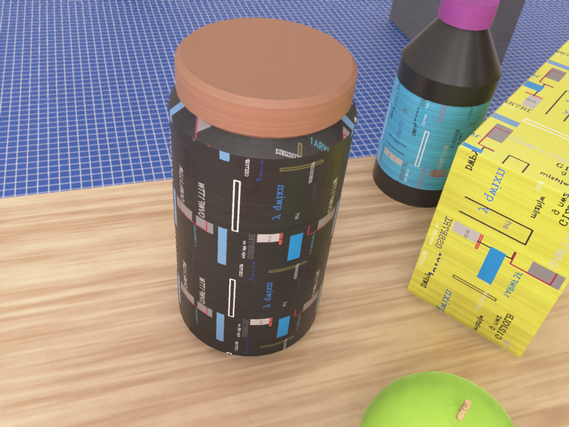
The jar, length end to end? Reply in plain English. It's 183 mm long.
Using the given value, 183 mm.

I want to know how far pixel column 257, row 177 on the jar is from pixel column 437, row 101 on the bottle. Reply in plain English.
It comes to 200 mm.

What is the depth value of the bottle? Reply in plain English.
Depth: 393 mm.

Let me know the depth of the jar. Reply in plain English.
242 mm from the camera.

